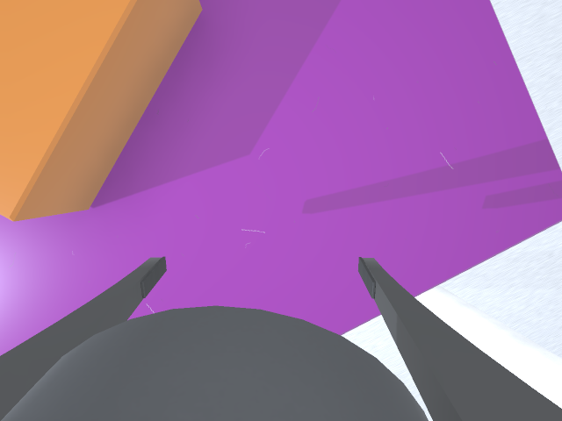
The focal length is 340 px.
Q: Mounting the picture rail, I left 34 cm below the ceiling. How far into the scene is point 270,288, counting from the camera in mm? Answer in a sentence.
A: Point 270,288 sits 211 millimetres from the camera.
